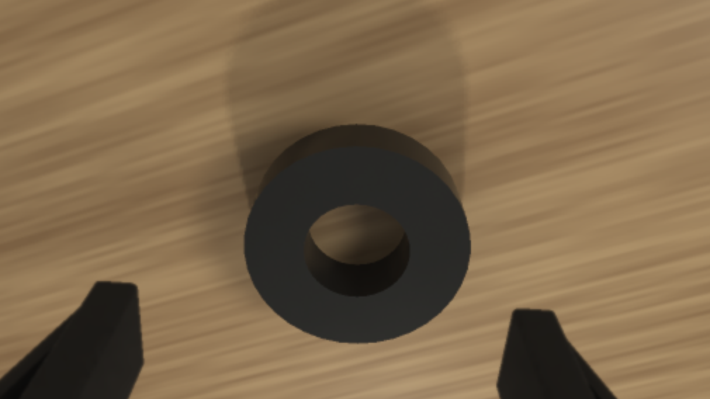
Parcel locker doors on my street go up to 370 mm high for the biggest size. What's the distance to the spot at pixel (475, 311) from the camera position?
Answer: about 226 mm
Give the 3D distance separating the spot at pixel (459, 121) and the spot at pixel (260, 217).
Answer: about 66 mm
